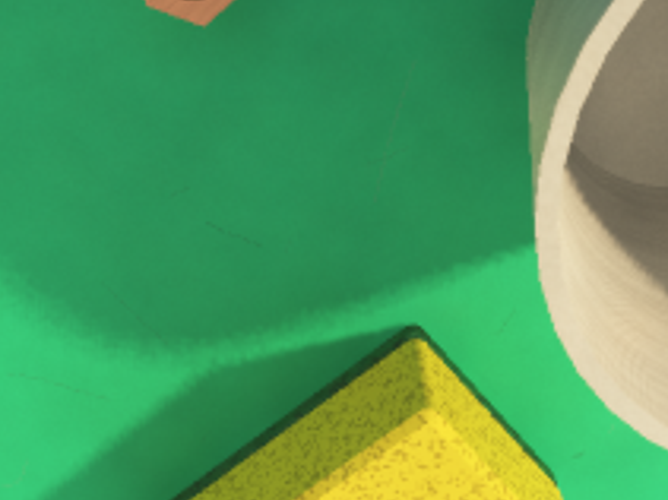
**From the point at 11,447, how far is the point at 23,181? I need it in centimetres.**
6.8

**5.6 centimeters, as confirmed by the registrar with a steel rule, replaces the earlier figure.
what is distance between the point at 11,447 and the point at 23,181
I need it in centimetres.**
5.6

